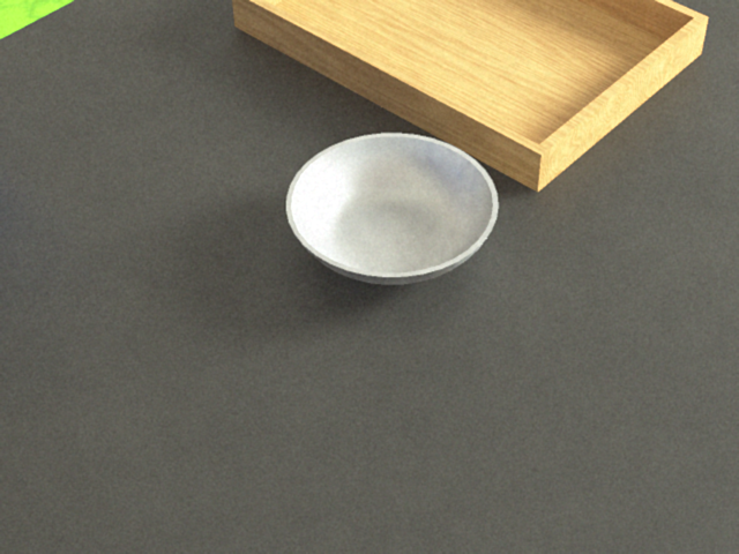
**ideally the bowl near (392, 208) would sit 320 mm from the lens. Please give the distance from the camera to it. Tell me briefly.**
About 804 mm from the camera.

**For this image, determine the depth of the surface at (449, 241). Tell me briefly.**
Maybe 782 mm.

